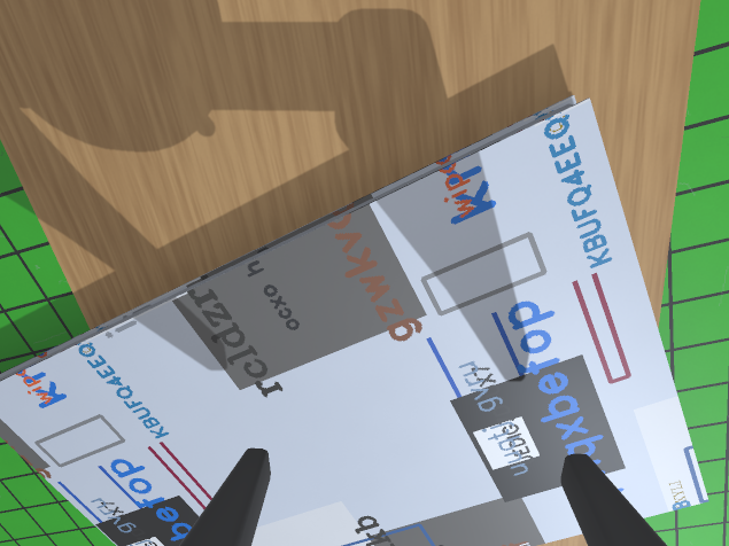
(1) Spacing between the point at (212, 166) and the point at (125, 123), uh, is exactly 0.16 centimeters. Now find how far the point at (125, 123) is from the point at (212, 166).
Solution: It looks closer to 2.9 centimeters, so I'd double-check that 0.16 centimeters.
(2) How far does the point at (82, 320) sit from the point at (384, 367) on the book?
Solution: Around 11.6 centimeters
